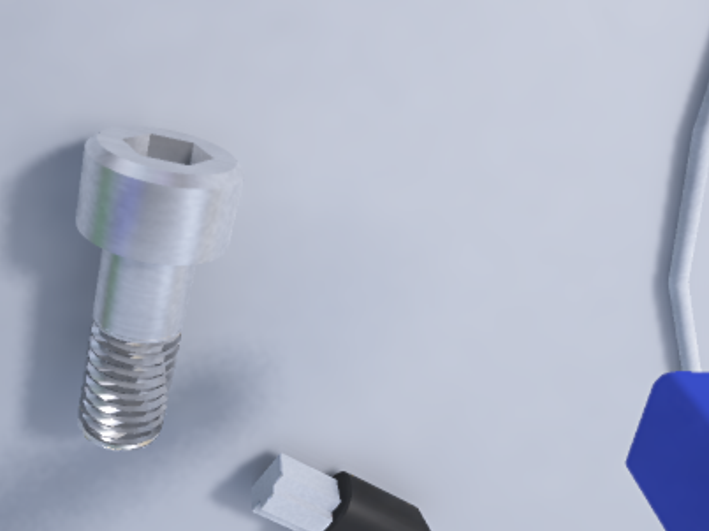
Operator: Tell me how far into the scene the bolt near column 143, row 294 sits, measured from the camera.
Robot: about 0.102 meters
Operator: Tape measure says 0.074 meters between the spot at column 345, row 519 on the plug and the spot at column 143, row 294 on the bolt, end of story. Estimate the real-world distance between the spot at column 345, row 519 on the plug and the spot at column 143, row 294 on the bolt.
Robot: 0.074 meters
